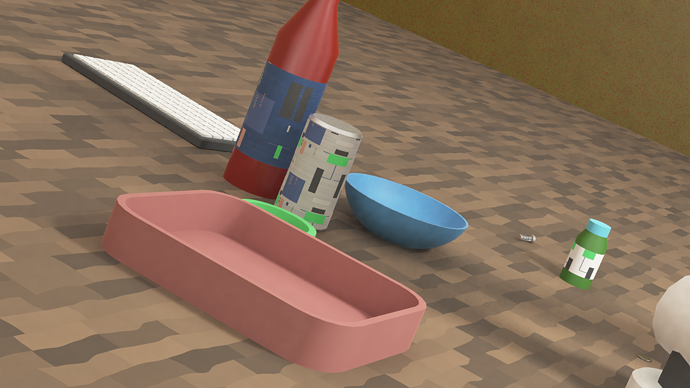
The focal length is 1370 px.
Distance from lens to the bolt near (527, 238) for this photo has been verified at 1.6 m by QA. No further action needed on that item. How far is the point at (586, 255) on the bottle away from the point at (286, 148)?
Straight line: 0.4 m.

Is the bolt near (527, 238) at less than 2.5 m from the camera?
Yes.

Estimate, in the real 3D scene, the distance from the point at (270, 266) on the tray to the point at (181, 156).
I get 0.3 m.

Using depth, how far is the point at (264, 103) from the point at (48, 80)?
It comes to 0.3 m.

